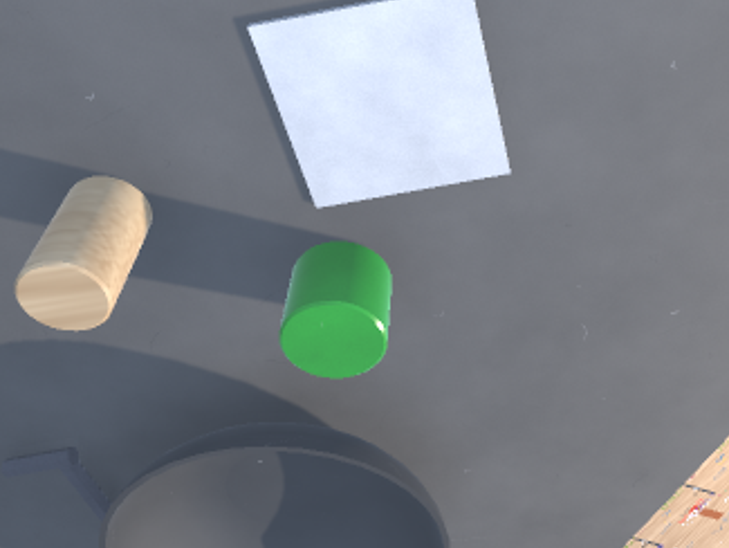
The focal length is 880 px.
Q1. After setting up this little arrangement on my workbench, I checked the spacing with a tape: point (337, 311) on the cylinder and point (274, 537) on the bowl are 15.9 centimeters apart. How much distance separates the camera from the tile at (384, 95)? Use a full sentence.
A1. Relative to the camera, the tile at (384, 95) sits at a depth of 25.3 centimeters.

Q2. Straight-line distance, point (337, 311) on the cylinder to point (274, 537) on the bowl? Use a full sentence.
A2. The direct distance between point (337, 311) on the cylinder and point (274, 537) on the bowl works out to 15.9 centimeters.

